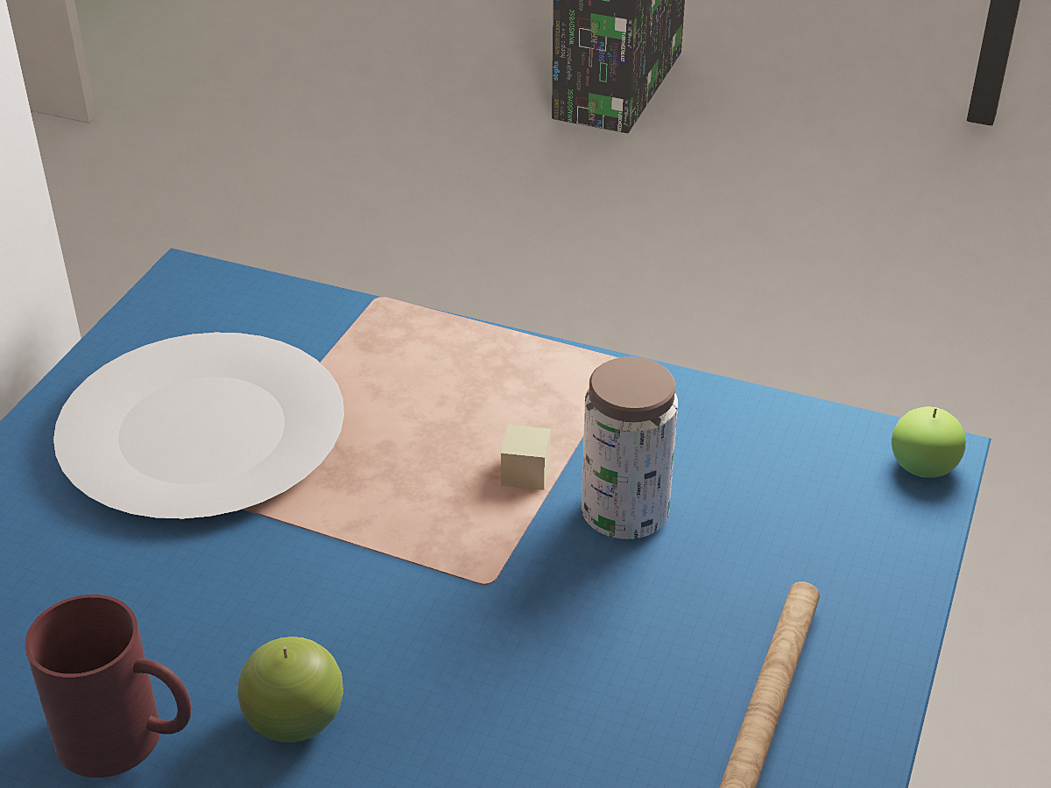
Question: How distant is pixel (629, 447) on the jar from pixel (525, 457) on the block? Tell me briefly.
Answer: Somewhere around 0.129m.

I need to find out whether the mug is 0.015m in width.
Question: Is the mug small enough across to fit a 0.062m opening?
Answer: Nope.

